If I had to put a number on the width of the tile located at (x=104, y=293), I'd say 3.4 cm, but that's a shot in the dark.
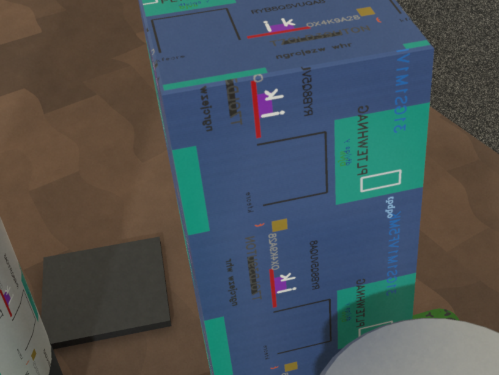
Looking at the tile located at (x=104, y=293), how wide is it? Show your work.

Depth ≈ 43.0 cm
Edge pixels: (41, 304), (165, 282)
Span in pixels = √((165 - 41)² + (304 - 282)²) = 126 px
Focal length ≈ 780 px
True span = depth × span in pixels / focal length = 43.0 × 126 / 780 = 6.9 cm
